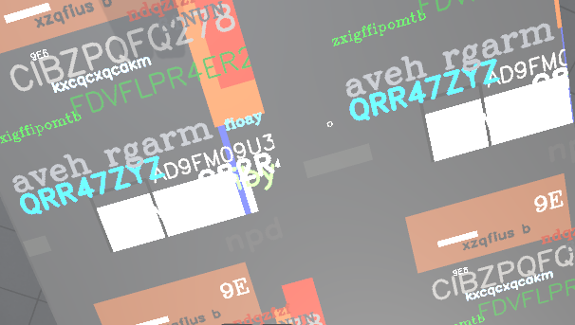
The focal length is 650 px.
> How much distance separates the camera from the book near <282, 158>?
15 cm
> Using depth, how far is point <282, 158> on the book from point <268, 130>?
0.8 cm
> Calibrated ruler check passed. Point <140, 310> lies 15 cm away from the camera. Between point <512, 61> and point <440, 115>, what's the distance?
1.8 cm
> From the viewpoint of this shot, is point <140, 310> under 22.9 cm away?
yes
